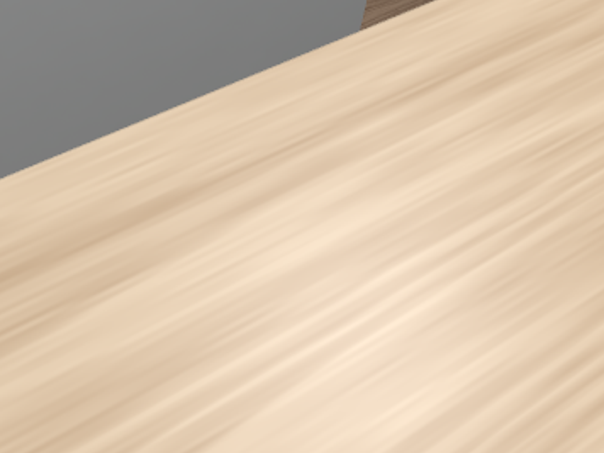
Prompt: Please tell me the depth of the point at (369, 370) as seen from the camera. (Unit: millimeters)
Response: ~295 mm

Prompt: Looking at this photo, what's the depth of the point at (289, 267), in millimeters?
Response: ~311 mm

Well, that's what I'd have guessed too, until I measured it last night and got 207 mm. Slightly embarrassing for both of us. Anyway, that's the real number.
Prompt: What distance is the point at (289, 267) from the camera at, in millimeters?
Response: 207 mm

